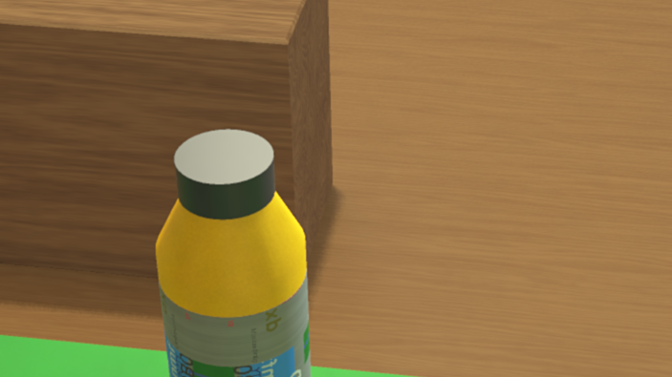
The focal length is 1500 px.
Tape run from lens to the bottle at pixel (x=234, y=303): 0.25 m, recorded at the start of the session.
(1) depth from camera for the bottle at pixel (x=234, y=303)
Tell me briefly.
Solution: The camera is separated from the bottle at pixel (x=234, y=303) by 0.25 m.
